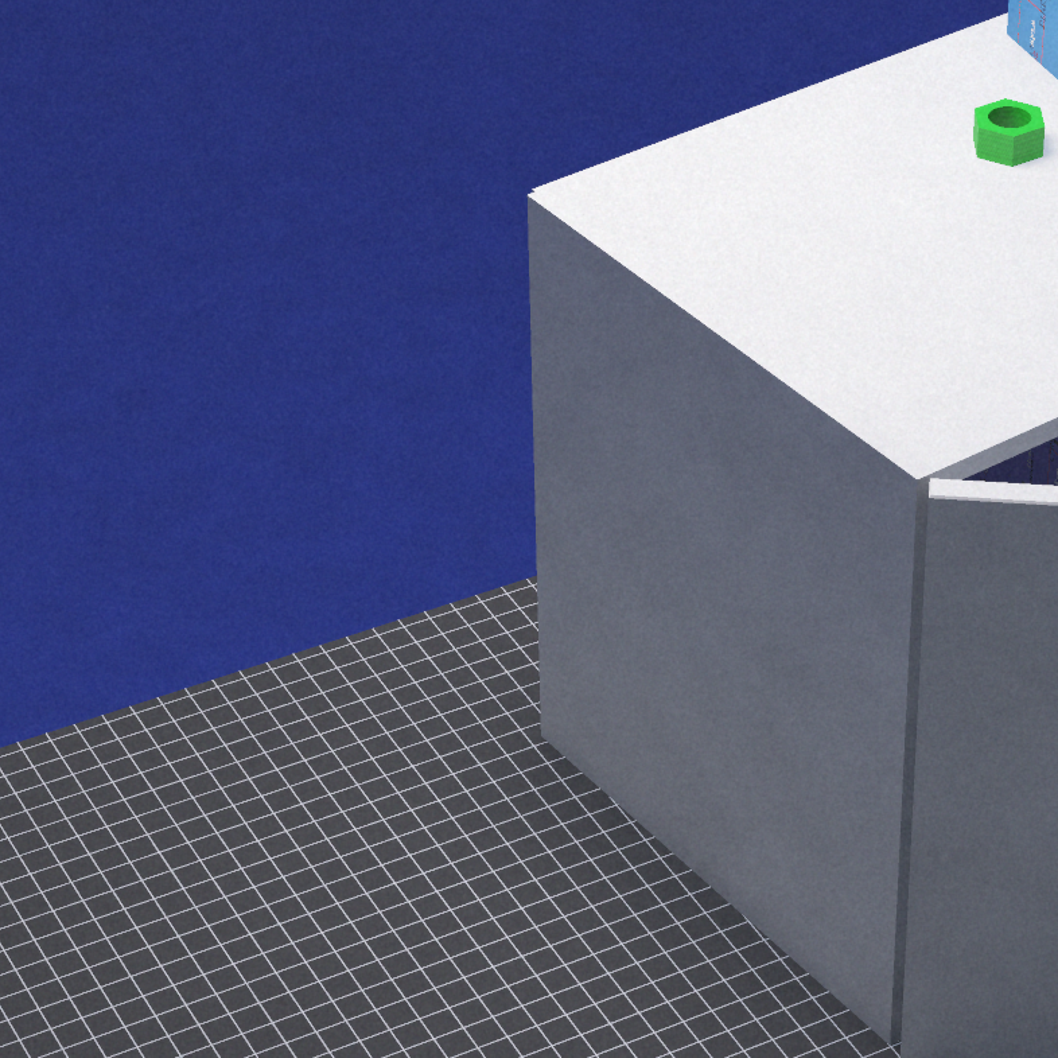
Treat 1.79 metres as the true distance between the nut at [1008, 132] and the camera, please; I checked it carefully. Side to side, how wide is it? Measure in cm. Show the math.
Depth = 179.0 cm, as given
Endpoints: (973, 132), (1043, 132)
Apparent span = 1043 - 973 = 70 px
Focal length ≈ 3740 px
Actual span = depth × apparent span / focal length = 179.0 × 70 / 3740 = 3.4 cm
